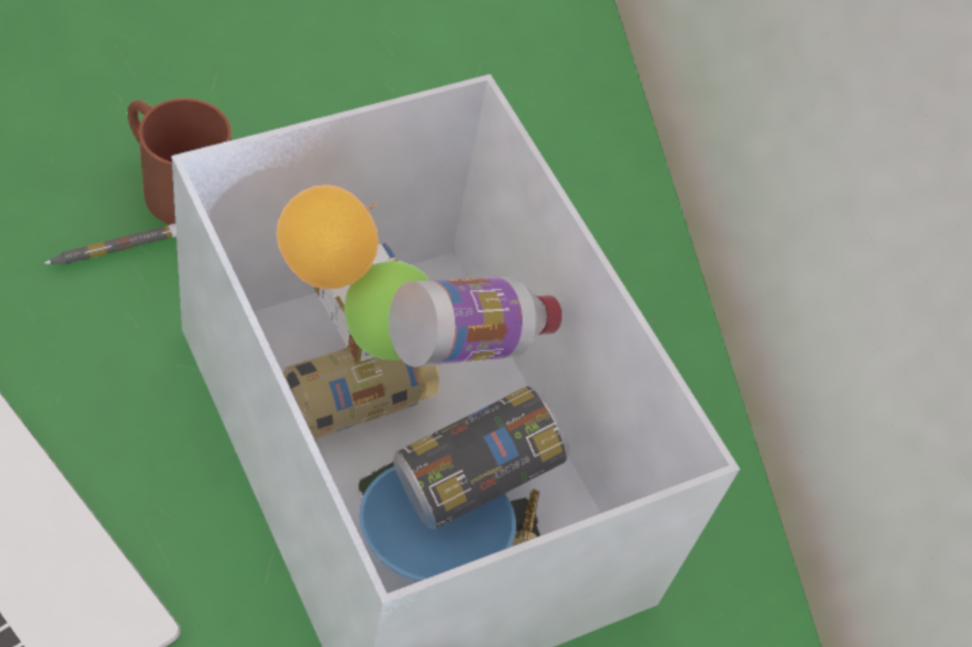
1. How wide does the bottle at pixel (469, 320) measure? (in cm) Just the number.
6
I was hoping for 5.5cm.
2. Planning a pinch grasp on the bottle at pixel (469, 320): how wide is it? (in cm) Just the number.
6
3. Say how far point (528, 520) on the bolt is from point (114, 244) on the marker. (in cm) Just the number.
43.9
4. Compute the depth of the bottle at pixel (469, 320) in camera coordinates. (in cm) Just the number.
100.8
